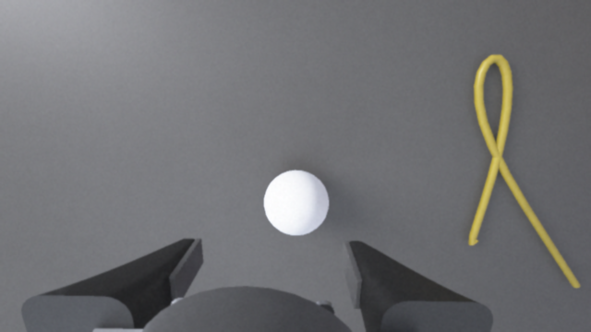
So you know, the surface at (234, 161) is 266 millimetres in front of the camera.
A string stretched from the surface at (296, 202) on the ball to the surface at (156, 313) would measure 136 millimetres.
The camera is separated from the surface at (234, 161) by 266 millimetres.
